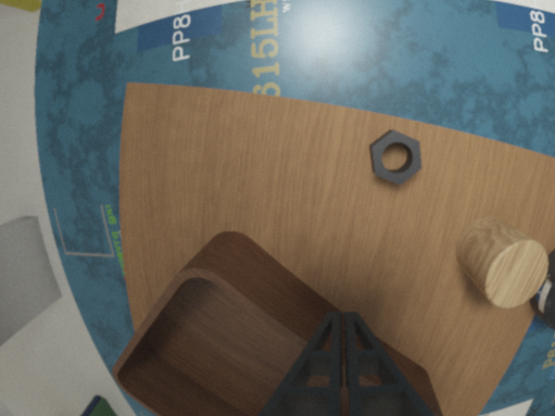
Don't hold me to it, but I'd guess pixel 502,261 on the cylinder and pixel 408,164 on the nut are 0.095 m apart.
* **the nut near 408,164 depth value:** 0.19 m.
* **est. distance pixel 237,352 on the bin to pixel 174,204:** 0.145 m.
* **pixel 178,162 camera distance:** 0.232 m.
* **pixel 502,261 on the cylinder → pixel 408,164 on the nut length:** 0.09 m.
